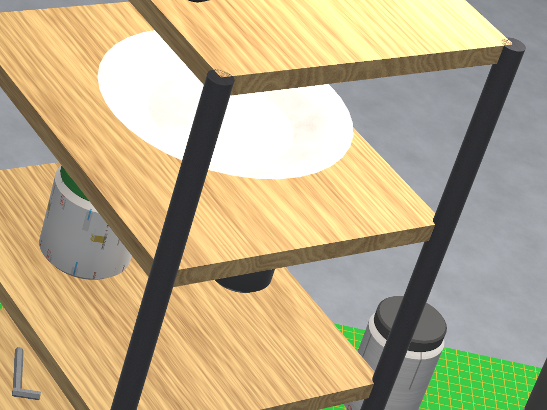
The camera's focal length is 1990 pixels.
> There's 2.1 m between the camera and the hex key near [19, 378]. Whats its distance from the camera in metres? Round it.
It's 2.1 m away.
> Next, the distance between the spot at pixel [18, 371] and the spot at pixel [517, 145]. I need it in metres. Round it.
I get 2.3 m.
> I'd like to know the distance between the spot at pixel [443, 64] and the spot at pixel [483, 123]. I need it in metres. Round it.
Straight line: 0.1 m.
